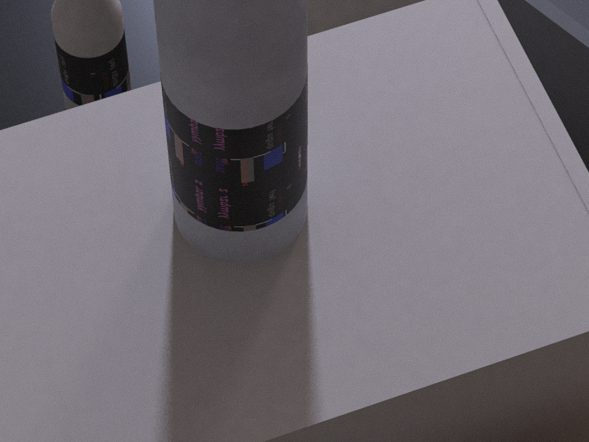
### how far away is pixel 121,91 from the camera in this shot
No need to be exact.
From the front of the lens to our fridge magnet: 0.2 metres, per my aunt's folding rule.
Somewhere near 1.9 metres.

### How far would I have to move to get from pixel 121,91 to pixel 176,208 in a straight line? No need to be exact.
About 0.5 metres apart.

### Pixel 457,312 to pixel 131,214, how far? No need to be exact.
I get 0.2 metres.

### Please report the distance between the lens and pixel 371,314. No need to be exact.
Somewhere near 1.4 metres.

